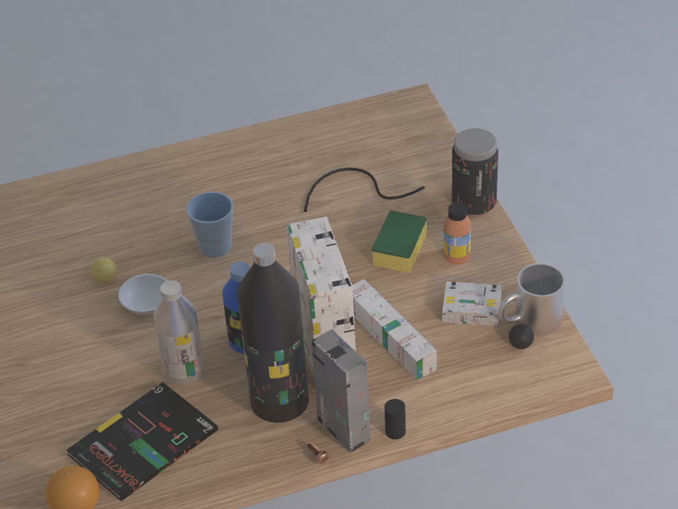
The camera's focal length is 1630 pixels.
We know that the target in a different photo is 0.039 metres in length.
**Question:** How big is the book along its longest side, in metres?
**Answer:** approx. 0.2 metres

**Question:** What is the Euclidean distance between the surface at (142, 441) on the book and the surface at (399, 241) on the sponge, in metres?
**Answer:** approx. 0.5 metres

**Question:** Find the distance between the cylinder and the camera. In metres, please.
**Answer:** approx. 2.4 metres

